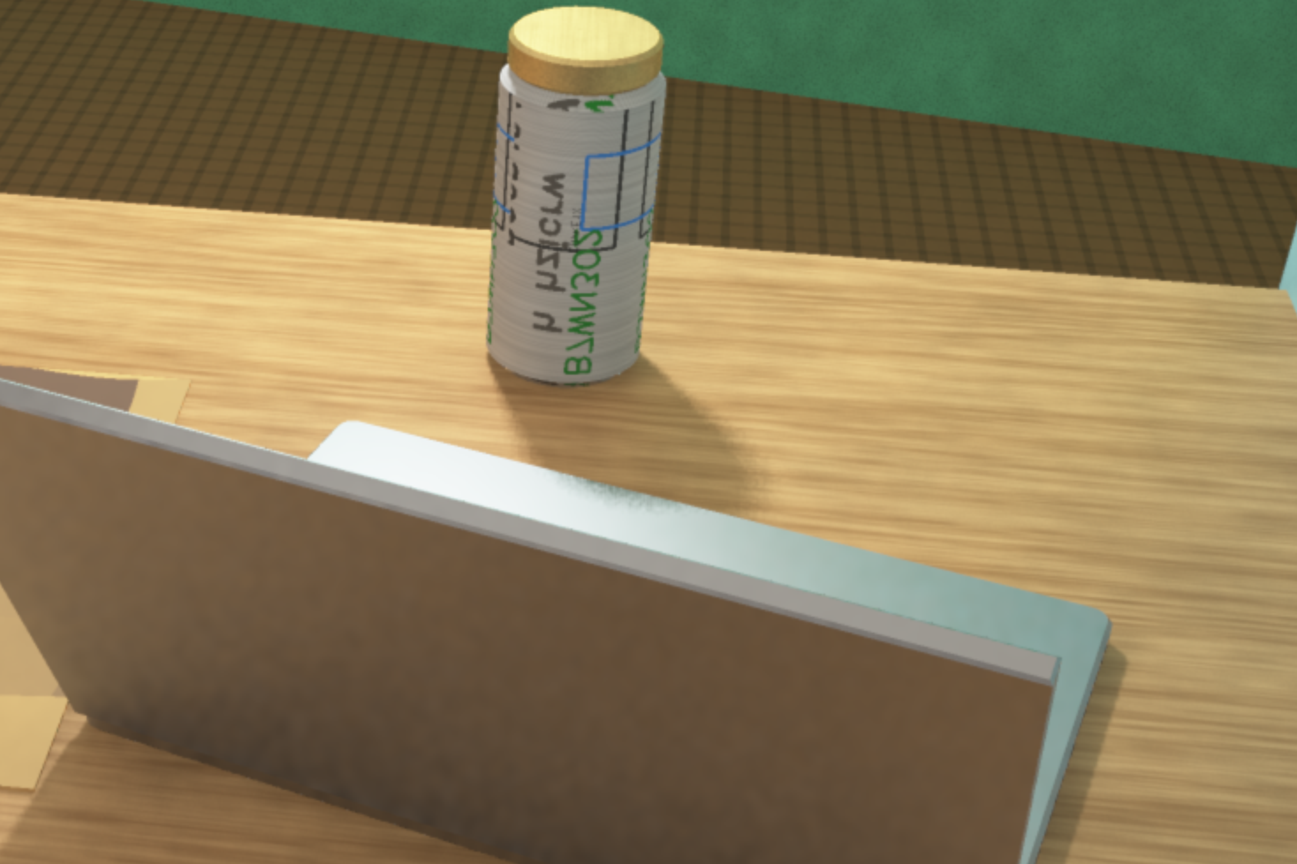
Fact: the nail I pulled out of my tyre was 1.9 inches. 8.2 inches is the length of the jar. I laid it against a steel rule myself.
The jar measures 3.4 inches across.
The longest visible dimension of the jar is 8.2 inches.
